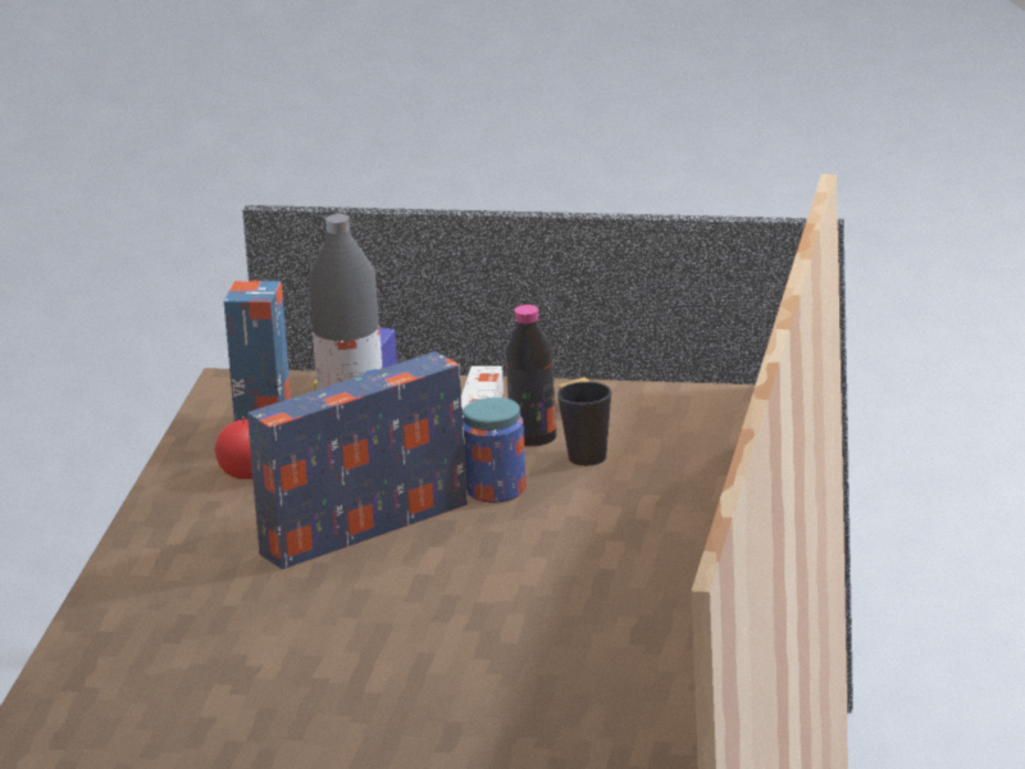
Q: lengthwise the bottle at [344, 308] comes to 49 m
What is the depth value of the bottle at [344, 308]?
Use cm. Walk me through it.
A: 49 m can't be right, so I'll go by the picture.
True span ≈ 22.1 cm
Edge pixels: (337, 214), (349, 379)
Apparent span = √((349 - 337)² + (379 - 214)²) = 165 px
Focal length ≈ 4080 px
Depth = focal length × true span / apparent span = 4080 × 22.1 / 165 = 546.5 cm
